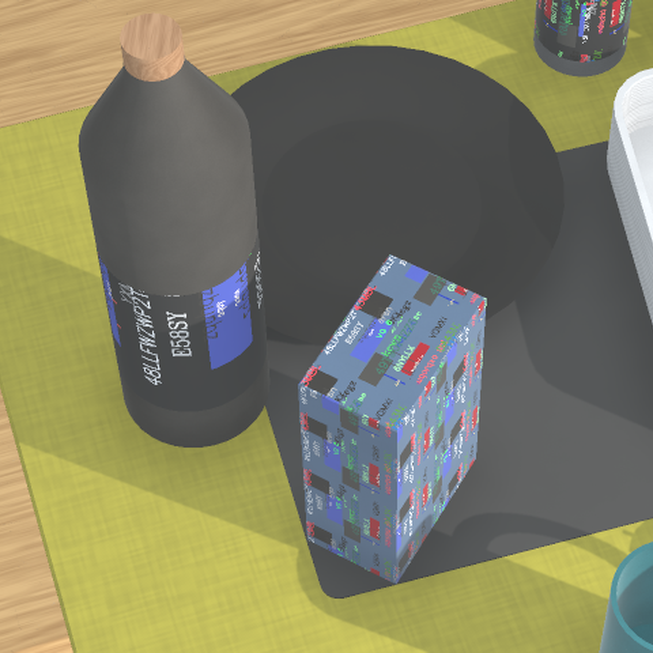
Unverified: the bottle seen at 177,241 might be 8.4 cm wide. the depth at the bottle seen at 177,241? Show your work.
Real size ≈ 8.4 cm
Edge pixels: (95, 237), (255, 223)
Apparent size = sqrt((255 - 95)^2 + (237 - 223)^2) = 161 px
Focal length ≈ 2210 px
Distance = focal length * real size / apparent size = 2210 * 8.4 / 161 = 115.3 cm
